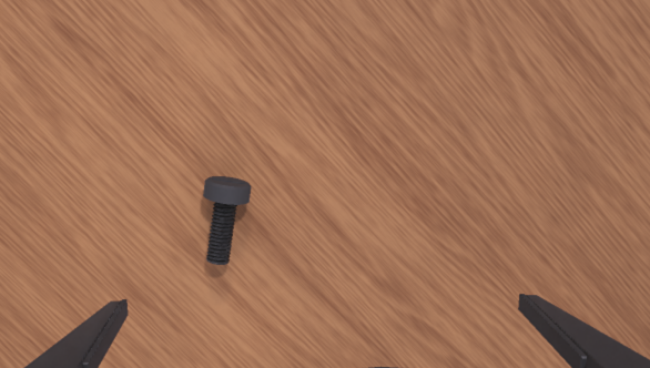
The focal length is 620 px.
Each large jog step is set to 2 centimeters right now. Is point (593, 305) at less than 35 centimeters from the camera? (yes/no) No
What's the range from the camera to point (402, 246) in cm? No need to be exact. 43
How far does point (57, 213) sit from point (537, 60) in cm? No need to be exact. 33
